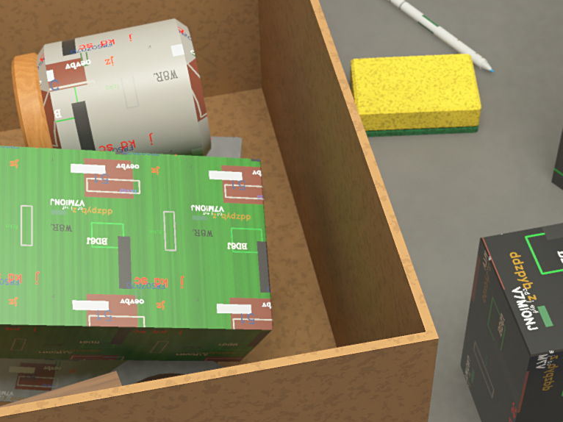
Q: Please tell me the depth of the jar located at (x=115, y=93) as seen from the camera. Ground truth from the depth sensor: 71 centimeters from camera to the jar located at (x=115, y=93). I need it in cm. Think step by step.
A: Distance from the camera = 71.0 cm (given)
No estimate is needed, so the answer is 71.0 cm.
